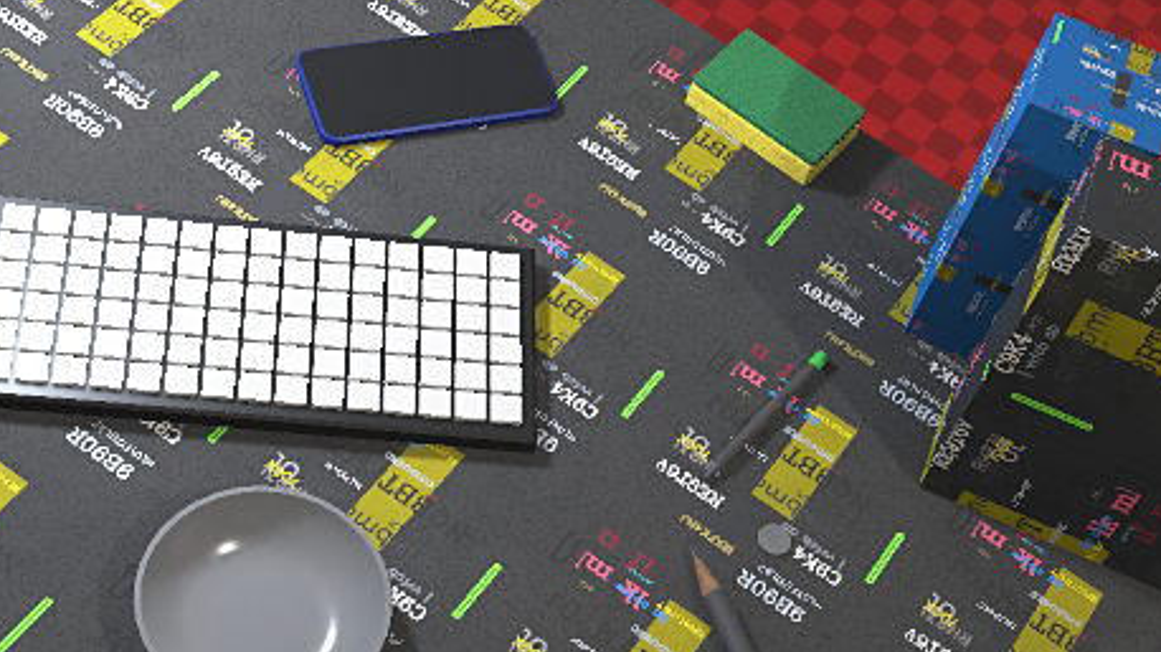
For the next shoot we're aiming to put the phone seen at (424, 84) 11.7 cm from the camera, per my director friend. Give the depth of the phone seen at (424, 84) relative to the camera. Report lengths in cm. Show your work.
True size: about 14.7 cm
Edges: (307, 100), (543, 66)
Size in pixels = sqrt((543 - 307)^2 + (100 - 66)^2) = 238 px
Focal length: about 2200 px
Depth = focal length * true size / size in pixels = 2200 * 14.7 / 238 = 135.9 cm
